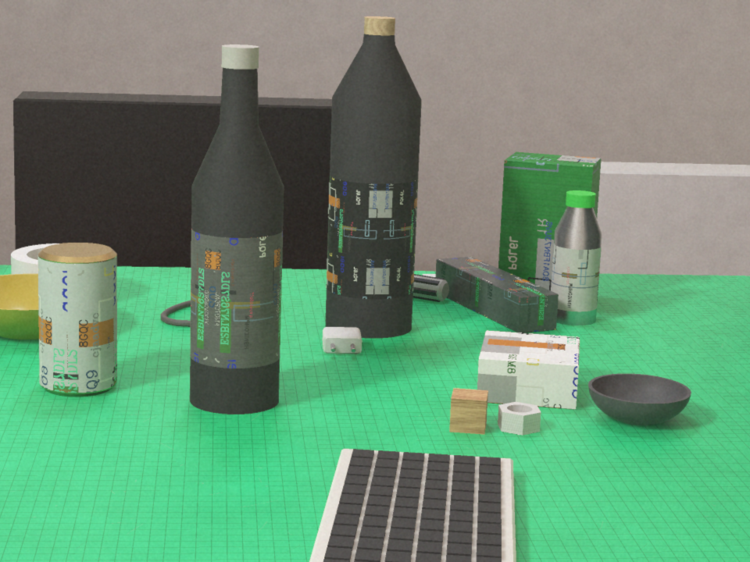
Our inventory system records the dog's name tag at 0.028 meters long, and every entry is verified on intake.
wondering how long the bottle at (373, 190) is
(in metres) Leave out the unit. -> 0.31
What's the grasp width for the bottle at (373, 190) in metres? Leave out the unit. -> 0.09
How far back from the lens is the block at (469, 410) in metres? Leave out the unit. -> 1.28
